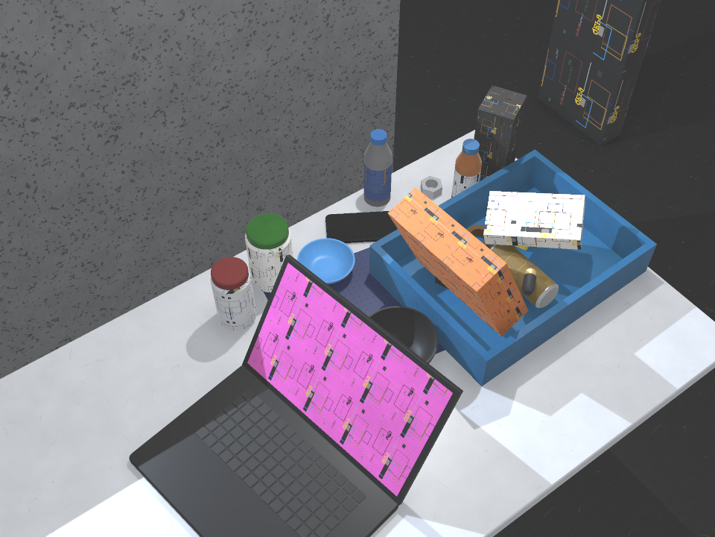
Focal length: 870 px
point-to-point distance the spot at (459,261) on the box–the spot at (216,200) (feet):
2.5
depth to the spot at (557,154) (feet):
9.2
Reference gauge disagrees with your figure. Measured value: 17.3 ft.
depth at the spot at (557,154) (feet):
17.3
